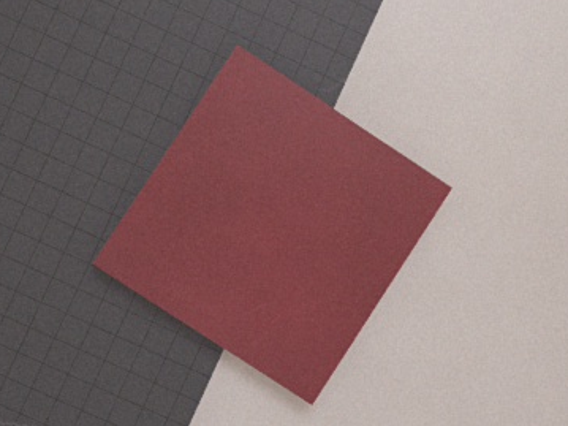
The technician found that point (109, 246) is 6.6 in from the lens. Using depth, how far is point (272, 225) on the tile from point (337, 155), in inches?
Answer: 1 in
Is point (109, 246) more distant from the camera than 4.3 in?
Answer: Yes
